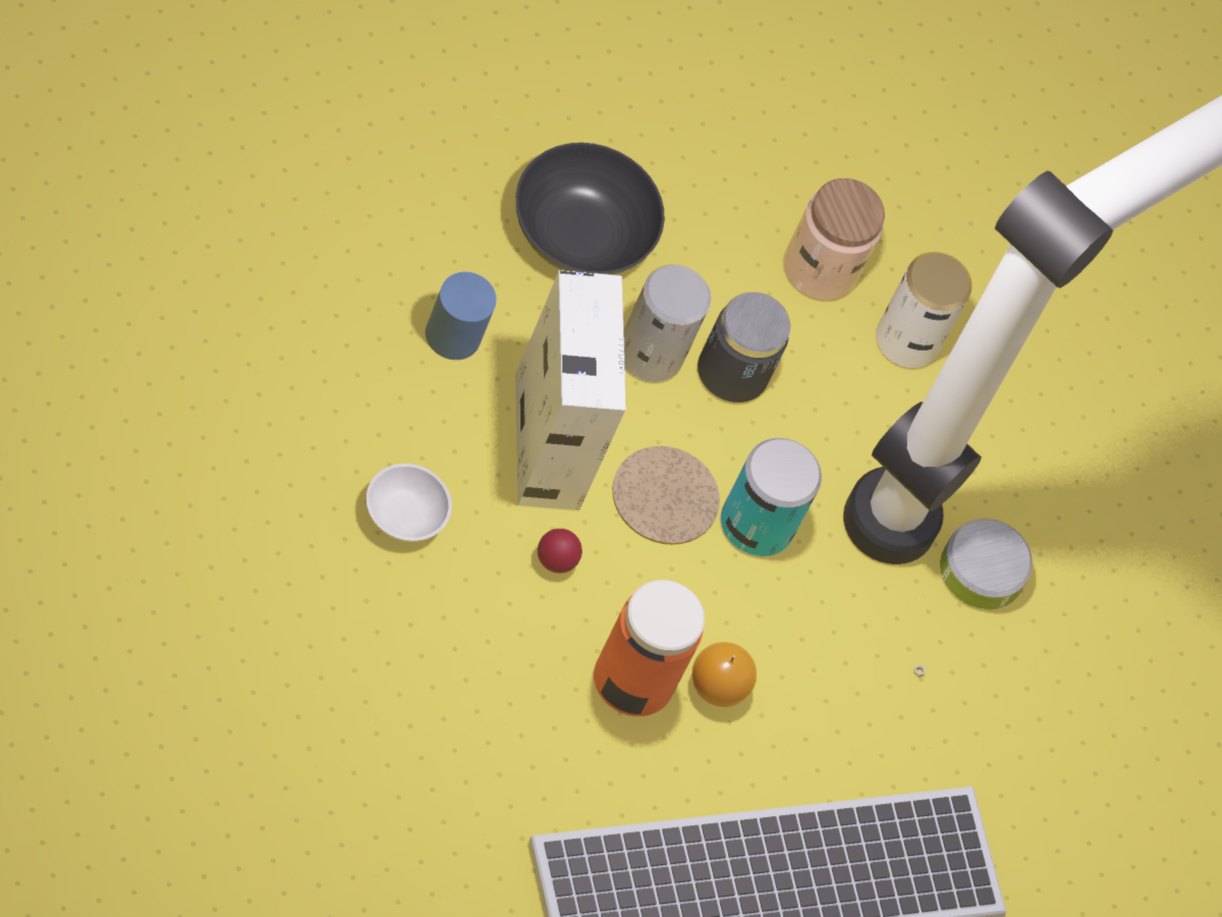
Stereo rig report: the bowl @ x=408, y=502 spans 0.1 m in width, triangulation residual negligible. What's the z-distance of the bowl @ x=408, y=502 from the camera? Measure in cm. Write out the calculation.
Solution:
True size = 10.0 cm (given)
Opposite edges: (367, 502), (450, 502)
Size in pixels = 450 - 367 = 83 px
Focal length ≈ 5520 px
Depth = focal length · true size / size in pixels = 5520 · 10.0 / 83 = 665.1 cm
